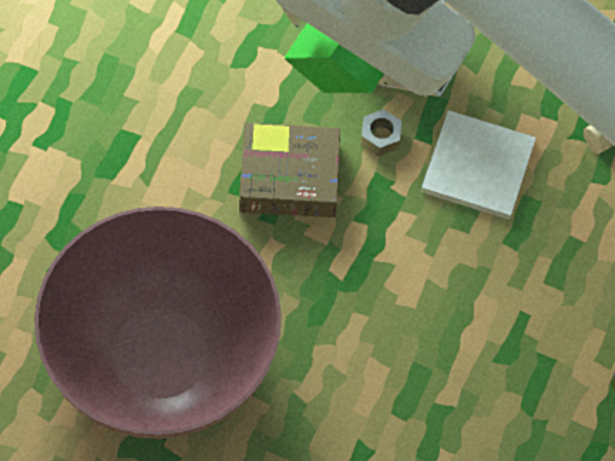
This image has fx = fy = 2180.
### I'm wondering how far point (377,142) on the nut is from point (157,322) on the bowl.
around 0.24 metres

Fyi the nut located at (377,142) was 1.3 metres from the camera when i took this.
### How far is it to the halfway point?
0.65 metres

